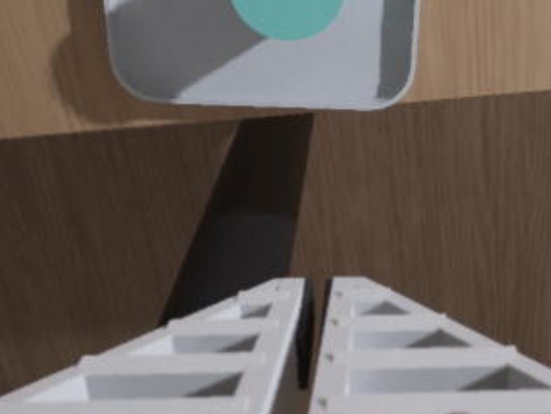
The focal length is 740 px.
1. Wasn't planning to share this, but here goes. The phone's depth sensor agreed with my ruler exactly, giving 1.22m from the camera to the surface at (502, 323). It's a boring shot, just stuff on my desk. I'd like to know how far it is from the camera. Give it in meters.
1.22 meters
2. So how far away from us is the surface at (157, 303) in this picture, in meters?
1.27 meters
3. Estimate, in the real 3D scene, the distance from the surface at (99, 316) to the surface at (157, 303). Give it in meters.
0.1 meters
